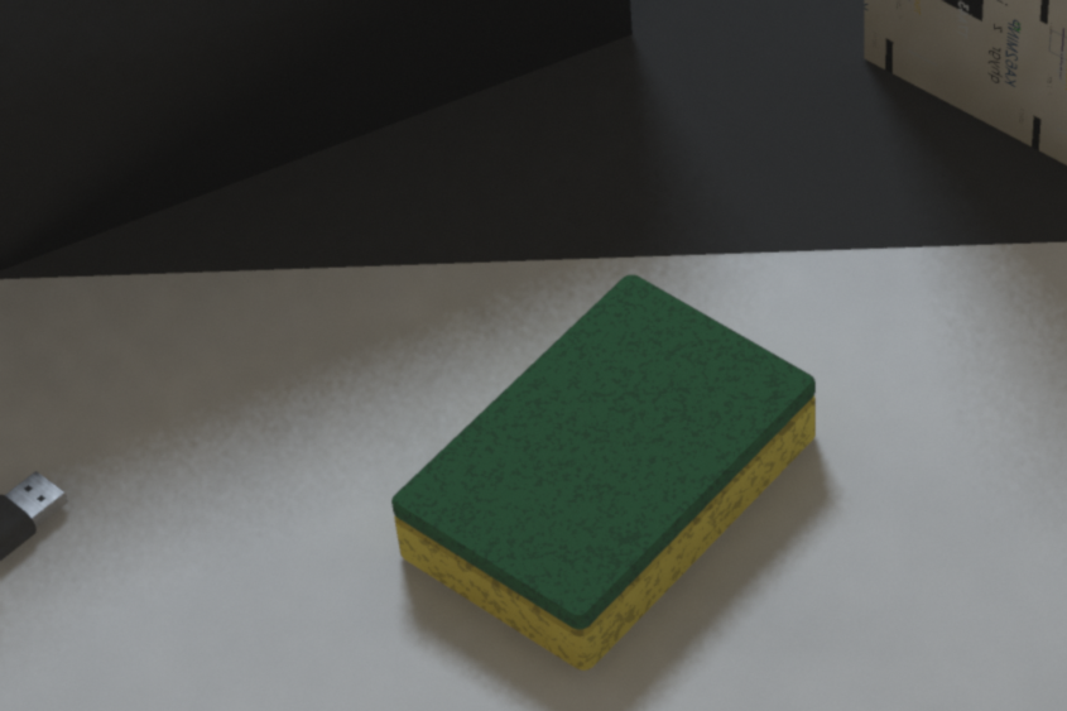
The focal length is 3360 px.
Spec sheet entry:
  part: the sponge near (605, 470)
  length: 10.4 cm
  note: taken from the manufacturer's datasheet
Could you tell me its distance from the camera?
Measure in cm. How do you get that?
Actual size ≈ 10.4 cm (your figure)
Endpoints: (474, 601), (734, 332)
Apparent size = √((734 − 474)² + (601 − 332)²) = 374 px
Depth = focal length × actual size ÷ apparent size = 3360 × 10.4 ÷ 374 = 93.4 cm
